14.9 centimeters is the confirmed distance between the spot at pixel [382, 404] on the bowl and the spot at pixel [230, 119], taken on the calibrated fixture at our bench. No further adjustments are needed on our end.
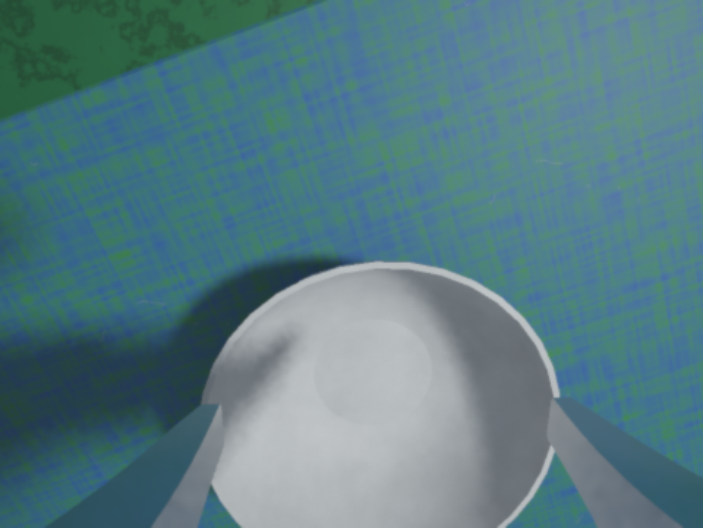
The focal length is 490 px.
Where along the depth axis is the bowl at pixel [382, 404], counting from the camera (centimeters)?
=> 24.3 centimeters
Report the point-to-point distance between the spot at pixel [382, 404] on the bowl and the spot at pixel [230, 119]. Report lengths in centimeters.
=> 14.9 centimeters
